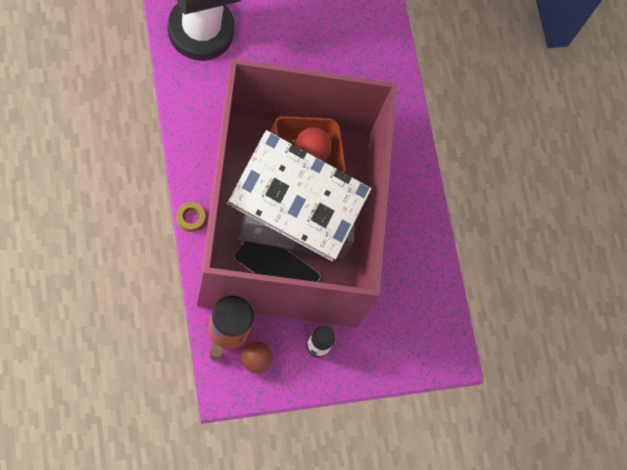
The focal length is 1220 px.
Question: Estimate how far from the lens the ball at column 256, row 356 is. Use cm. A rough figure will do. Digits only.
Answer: 217

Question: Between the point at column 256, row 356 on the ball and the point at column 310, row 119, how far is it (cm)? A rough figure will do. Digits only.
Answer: 44

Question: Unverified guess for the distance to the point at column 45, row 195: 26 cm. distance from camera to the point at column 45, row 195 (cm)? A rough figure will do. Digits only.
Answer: 307

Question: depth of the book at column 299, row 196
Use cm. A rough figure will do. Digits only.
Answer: 214

